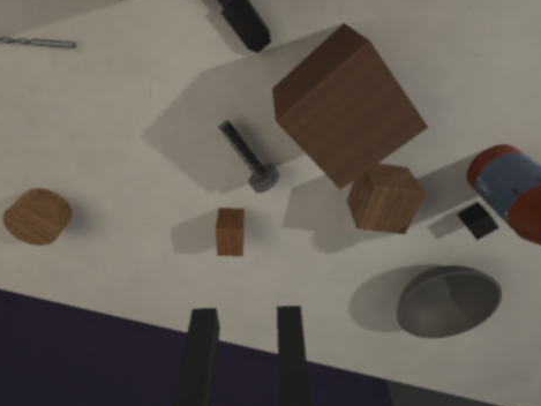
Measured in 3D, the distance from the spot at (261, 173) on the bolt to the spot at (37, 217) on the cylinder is 17.6 centimetres.
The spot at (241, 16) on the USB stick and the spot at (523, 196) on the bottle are 21.3 centimetres apart.
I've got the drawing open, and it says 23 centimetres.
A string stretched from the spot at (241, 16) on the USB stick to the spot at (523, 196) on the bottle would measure 23 centimetres.
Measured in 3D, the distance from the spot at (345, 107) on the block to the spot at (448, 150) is 14.1 centimetres.
